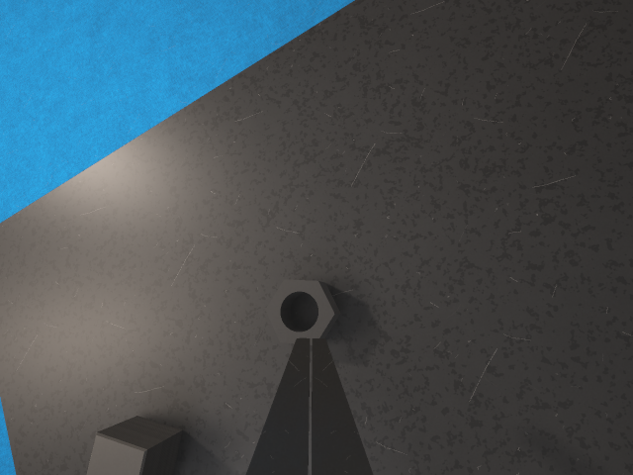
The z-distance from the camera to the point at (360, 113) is 26 centimeters.
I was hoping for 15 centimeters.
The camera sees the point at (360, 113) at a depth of 26 centimeters.
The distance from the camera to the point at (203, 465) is 24 centimeters.
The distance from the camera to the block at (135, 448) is 22 centimeters.
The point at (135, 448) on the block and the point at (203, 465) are 5 centimeters apart.
